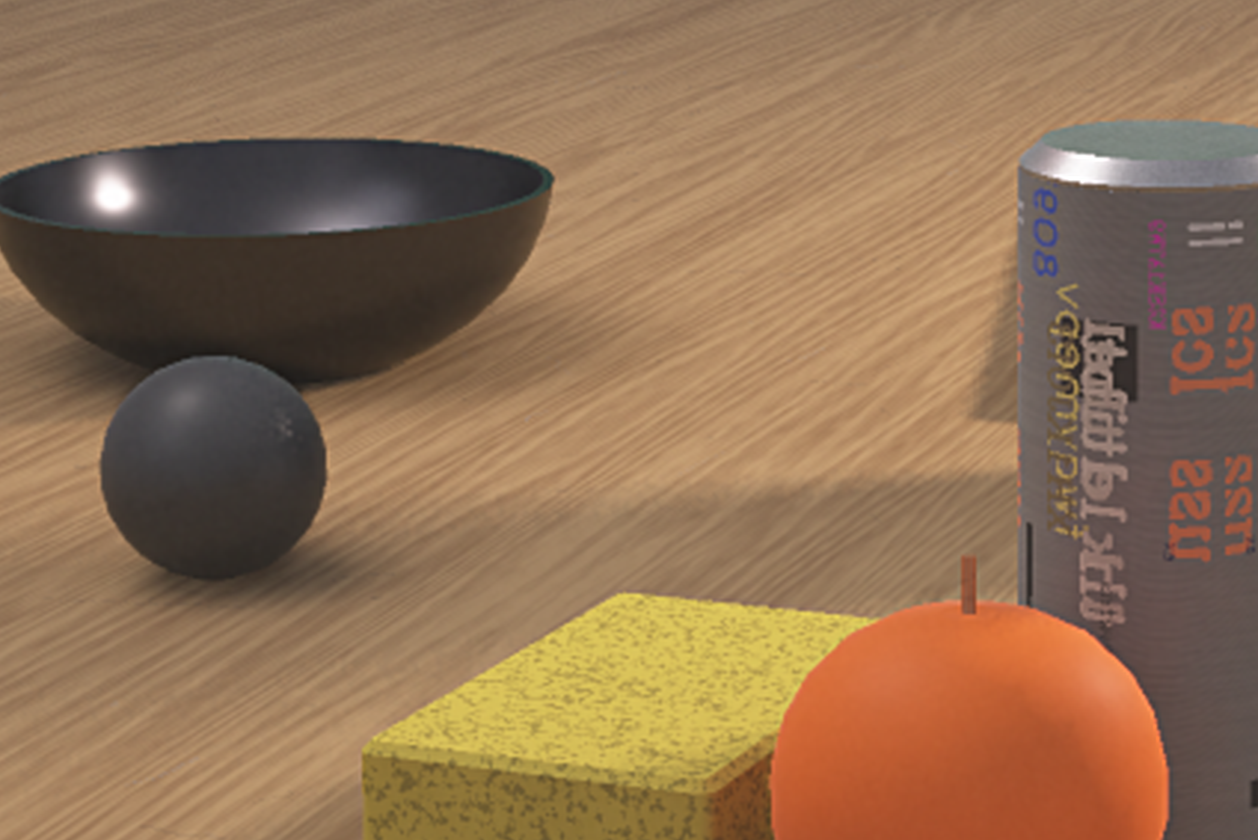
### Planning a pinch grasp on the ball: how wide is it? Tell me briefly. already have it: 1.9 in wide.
1.9 in, going by the figure you gave.

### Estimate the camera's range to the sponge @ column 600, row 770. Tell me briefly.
That's 27.9 in.

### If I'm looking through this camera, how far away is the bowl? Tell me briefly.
42.3 in.

